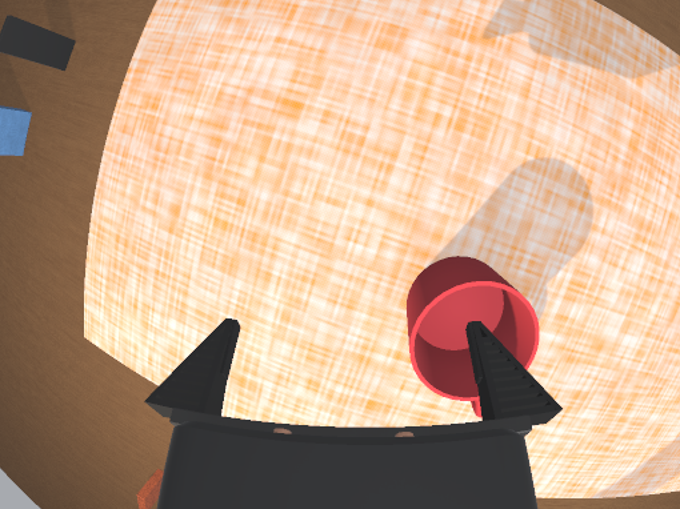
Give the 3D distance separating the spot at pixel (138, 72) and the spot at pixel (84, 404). Roughly 222.8cm in a straight line.
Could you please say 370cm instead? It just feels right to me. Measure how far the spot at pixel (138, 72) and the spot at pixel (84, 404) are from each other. Straight line: 222.8cm.
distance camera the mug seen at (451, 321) 28.3cm.
